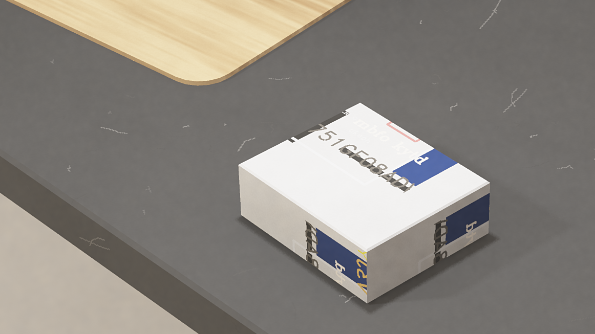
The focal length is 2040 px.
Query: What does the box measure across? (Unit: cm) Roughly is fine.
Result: approx. 9 centimetres
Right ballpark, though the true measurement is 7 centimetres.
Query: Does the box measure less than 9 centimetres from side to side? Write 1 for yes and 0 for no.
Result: 1
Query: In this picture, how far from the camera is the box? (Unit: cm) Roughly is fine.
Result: approx. 68 centimetres
